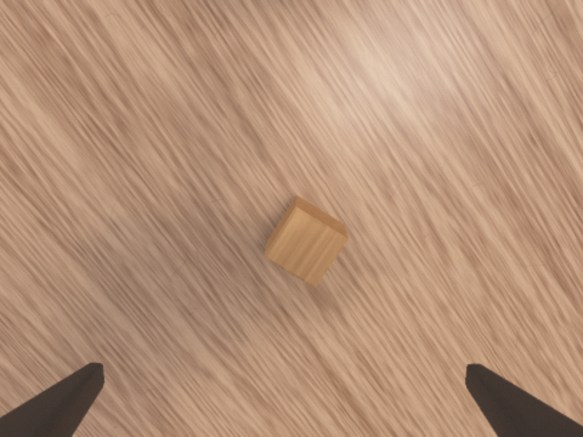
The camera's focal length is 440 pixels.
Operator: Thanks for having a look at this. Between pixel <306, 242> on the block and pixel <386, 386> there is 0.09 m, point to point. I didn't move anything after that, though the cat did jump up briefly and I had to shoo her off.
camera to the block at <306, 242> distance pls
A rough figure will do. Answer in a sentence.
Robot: The depth of the block at <306, 242> is 0.17 m.
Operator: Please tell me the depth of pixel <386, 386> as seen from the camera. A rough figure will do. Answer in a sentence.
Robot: Pixel <386, 386> is at a depth of 0.21 m.
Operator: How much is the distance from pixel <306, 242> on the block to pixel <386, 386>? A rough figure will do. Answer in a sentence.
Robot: The segment joining pixel <306, 242> on the block and pixel <386, 386> has a length of 0.09 m.
